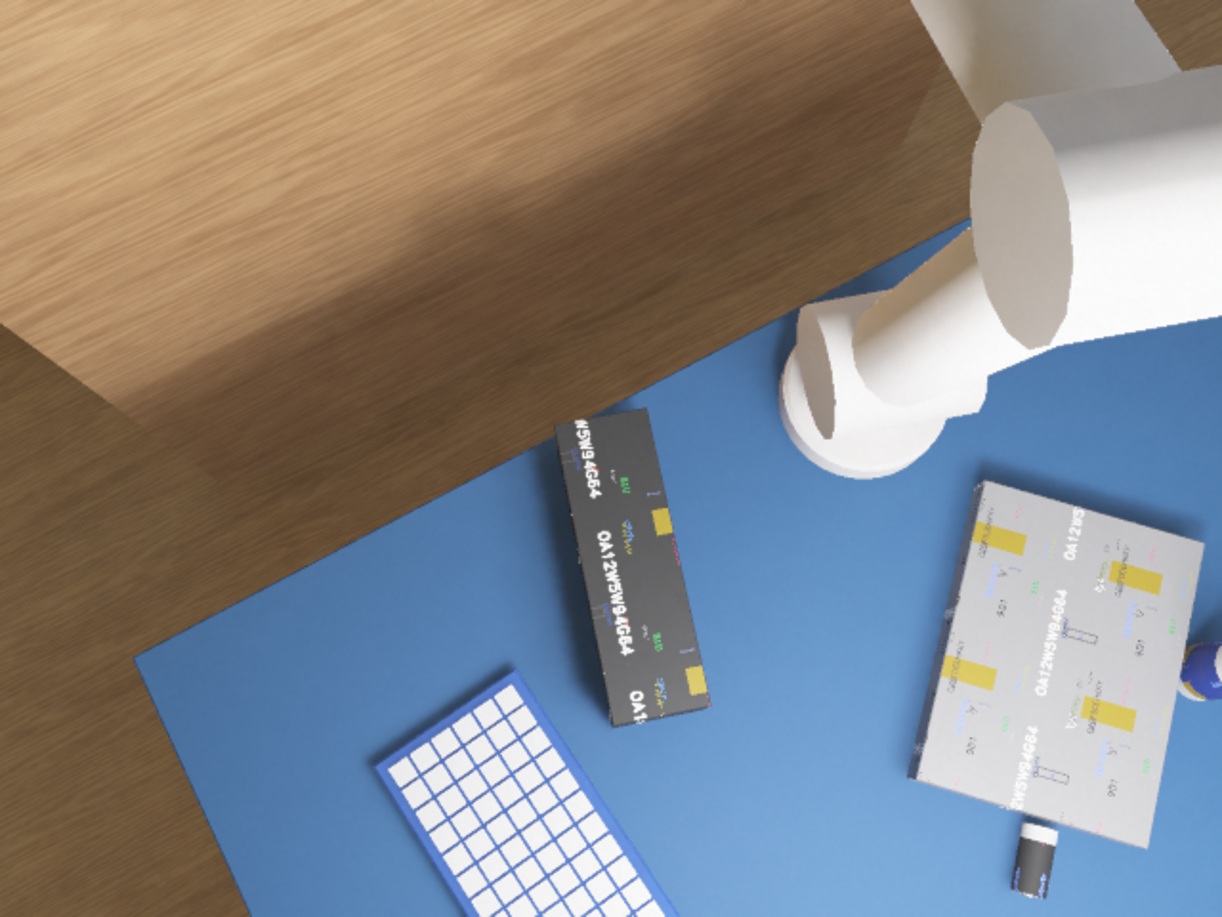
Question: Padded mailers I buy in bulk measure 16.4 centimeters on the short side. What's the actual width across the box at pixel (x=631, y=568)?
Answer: The true width of the box at pixel (x=631, y=568) is 7.2 centimeters.

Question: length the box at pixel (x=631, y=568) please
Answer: The true length of the box at pixel (x=631, y=568), not its pixel size, is 22.6 centimeters.

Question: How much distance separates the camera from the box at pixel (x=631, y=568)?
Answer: Measured from the camera, the box at pixel (x=631, y=568) is 92.4 centimeters away.

